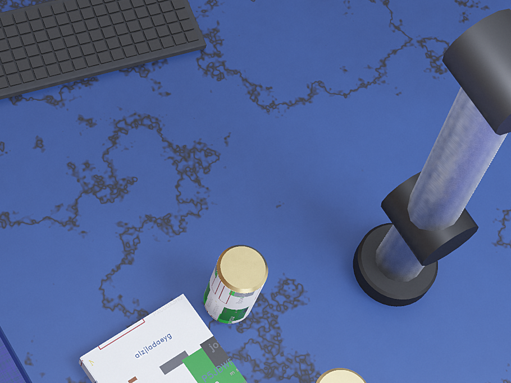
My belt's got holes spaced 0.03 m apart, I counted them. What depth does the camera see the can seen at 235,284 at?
1.78 m.
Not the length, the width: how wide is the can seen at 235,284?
0.06 m.
